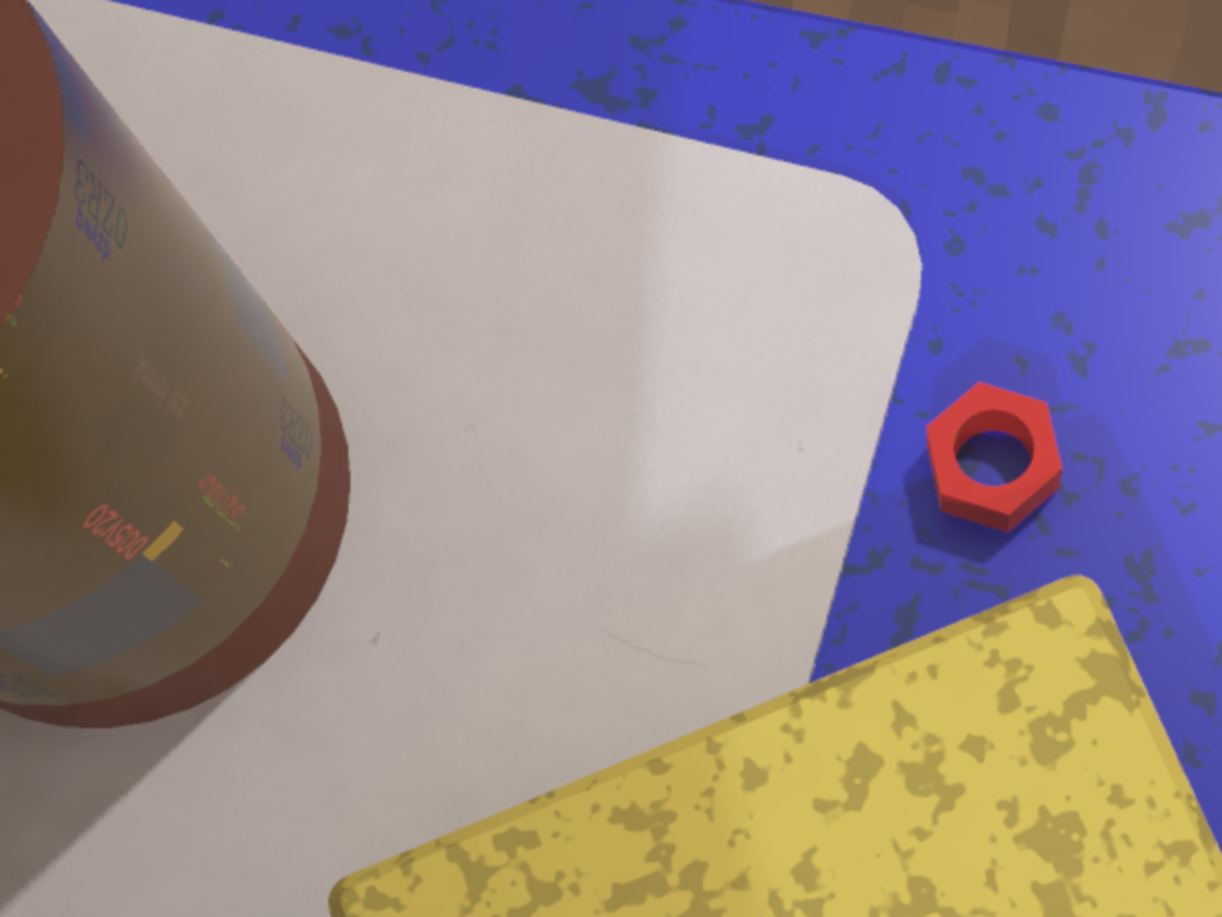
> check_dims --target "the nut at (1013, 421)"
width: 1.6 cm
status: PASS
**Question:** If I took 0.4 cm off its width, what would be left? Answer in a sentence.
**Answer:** That comes to 1.2 cm.

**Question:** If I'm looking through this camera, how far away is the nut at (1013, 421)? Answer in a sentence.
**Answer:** Relative to the camera, the nut at (1013, 421) sits at a depth of 30 cm.

